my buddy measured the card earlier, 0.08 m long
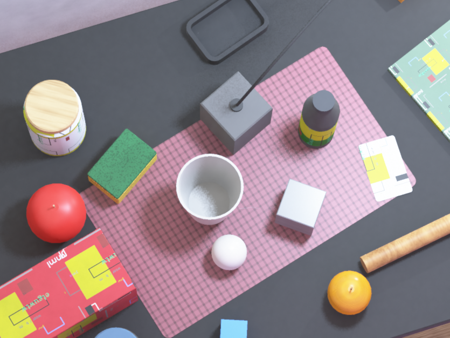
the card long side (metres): 0.08
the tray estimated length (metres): 0.11
